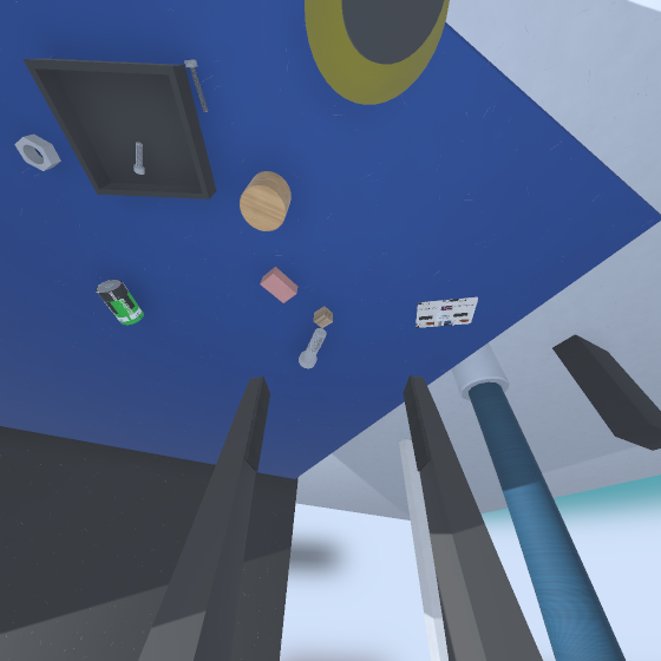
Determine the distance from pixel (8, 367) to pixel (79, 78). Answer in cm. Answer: Looks like 62.8 cm.
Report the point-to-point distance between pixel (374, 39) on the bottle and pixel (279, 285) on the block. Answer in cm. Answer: Roughly 29.8 cm.
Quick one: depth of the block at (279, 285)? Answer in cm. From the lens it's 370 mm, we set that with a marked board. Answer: That's 37 cm.
